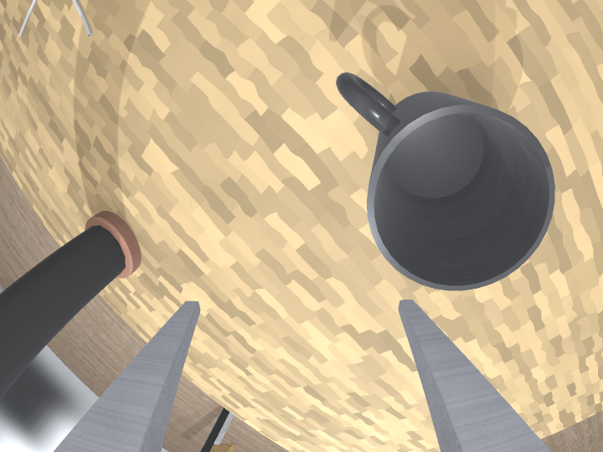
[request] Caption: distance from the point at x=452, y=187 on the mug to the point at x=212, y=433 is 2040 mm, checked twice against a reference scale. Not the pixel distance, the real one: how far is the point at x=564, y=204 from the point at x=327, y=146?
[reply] 212 mm
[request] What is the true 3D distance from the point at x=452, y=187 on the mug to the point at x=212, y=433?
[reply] 2040 mm
